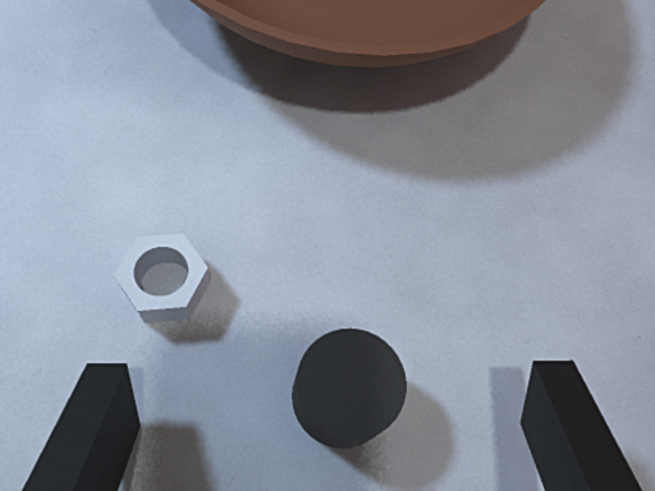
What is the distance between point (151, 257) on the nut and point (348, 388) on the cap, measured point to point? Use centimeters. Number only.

6

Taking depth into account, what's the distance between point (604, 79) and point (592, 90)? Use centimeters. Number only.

0.7

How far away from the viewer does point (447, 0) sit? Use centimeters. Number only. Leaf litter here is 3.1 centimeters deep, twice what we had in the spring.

20.2

